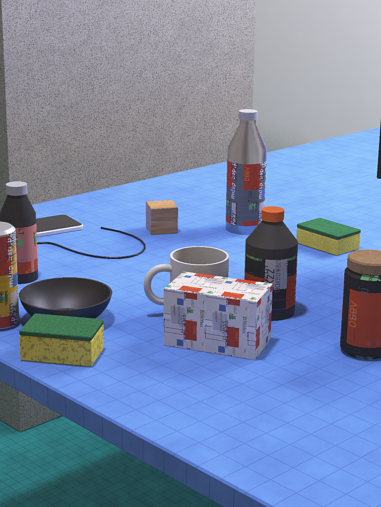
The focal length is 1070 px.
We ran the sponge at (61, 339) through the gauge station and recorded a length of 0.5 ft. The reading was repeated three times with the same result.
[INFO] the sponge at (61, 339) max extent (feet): 0.5
